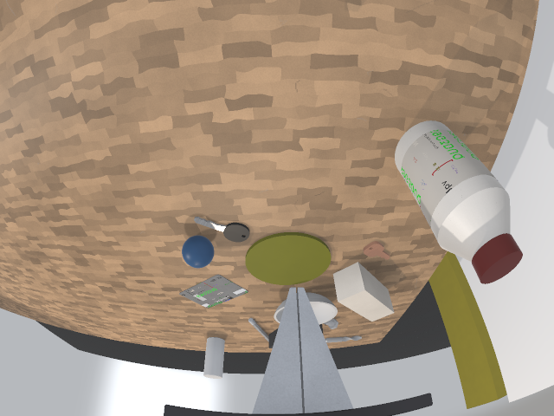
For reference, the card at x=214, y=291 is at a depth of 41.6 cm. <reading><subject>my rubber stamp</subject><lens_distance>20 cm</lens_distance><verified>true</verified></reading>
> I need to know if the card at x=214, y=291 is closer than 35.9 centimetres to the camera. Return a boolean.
false
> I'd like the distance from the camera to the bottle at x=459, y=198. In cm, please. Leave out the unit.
15.6
